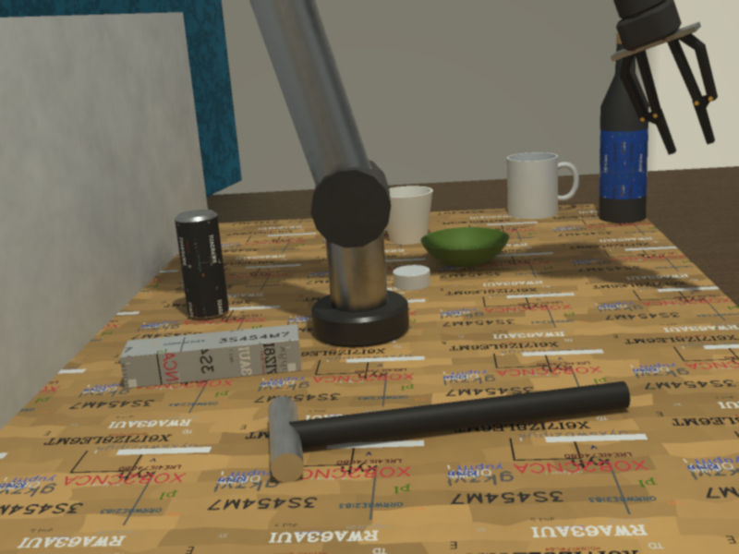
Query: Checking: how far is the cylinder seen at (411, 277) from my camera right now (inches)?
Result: 45 in
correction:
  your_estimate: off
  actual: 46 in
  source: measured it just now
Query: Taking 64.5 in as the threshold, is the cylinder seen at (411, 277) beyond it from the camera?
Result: no
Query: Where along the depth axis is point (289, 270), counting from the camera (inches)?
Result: 51.3 in
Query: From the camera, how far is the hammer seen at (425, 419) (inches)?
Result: 30.1 in
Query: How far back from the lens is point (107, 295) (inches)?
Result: 44.6 in
